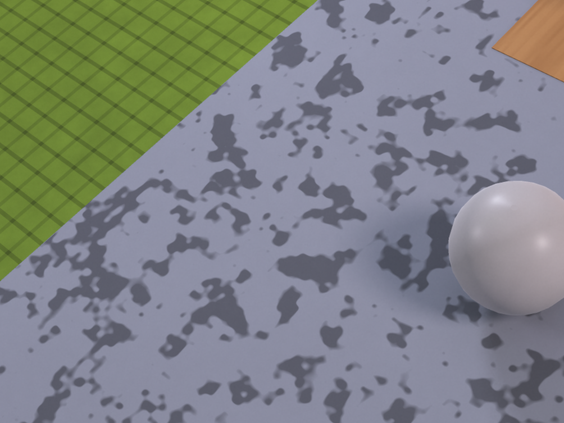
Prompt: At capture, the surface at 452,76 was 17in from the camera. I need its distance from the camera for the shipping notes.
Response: 17in

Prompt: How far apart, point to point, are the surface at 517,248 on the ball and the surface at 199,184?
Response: around 5.1in

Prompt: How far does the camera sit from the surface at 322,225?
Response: around 15.8in

